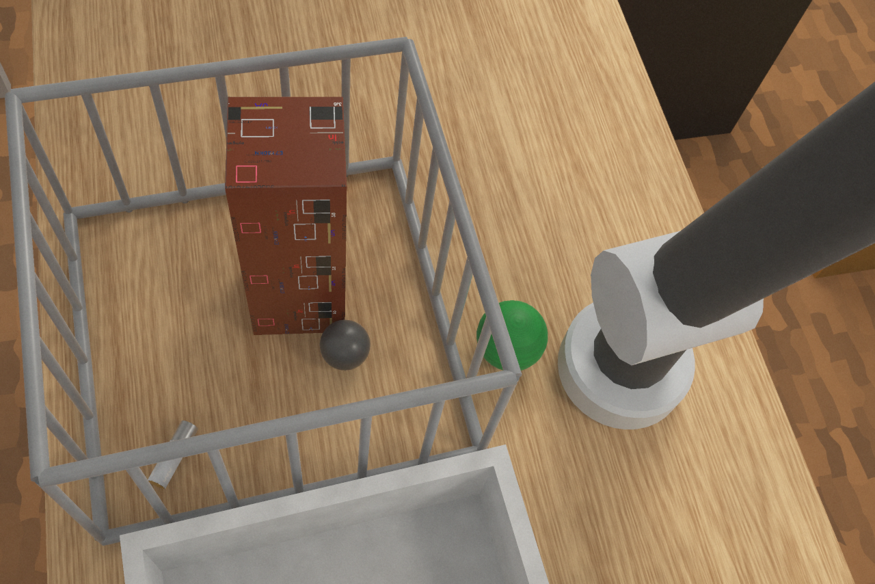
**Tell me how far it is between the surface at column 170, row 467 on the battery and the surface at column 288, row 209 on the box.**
Estimated: 226 millimeters.

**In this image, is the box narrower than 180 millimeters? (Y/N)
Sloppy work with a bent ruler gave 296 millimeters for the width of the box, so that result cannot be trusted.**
Y

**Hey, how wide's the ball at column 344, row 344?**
About 38 millimeters across.

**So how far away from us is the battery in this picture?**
It's about 665 millimeters away.

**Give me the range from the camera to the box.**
It's 574 millimeters away.

